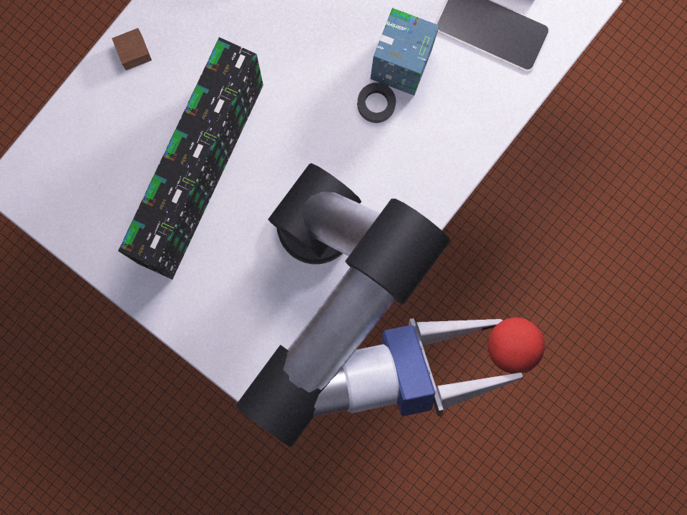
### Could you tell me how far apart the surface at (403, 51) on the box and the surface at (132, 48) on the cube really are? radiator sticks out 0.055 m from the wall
0.39 m

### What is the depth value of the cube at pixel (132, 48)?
1.92 m

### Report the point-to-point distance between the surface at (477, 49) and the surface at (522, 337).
0.5 m

